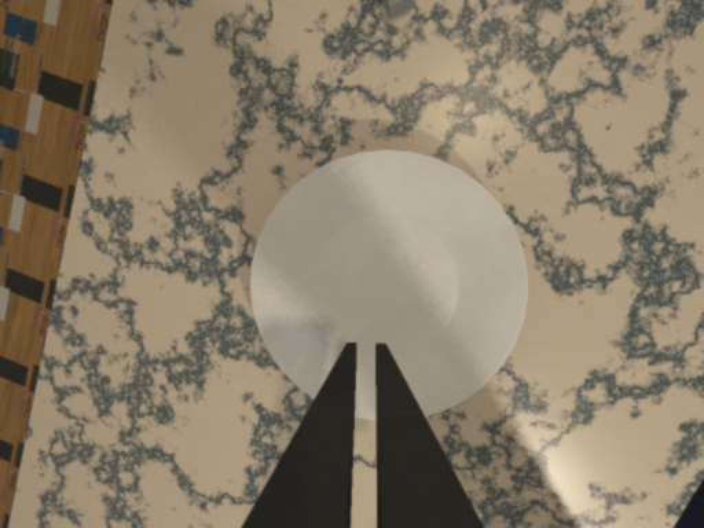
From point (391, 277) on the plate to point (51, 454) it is 39.4 cm.
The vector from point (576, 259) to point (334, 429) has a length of 24.4 cm.
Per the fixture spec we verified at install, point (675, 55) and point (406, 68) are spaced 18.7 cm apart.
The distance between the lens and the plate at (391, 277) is 26.7 cm.
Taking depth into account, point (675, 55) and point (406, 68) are 18.7 cm apart.
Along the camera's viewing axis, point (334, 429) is 9.8 cm out.
